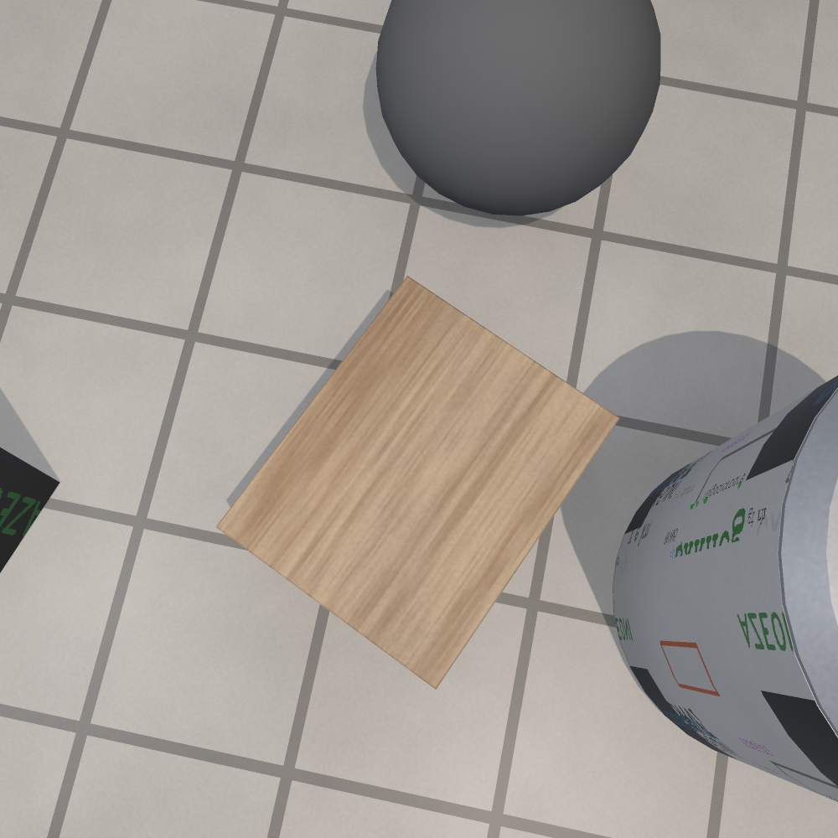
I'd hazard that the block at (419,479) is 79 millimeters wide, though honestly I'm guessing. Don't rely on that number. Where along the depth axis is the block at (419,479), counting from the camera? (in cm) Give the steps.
Physical size: about 5.4 cm
Edge pixels: (310, 404), (527, 553)
Apparent size = sqrt((527 - 310)^2 + (553 - 404)^2) = 263 px
Focal length: about 890 px
Depth = focal length * physical size / apparent size = 890 * 5.4 / 263 = 18.3 cm
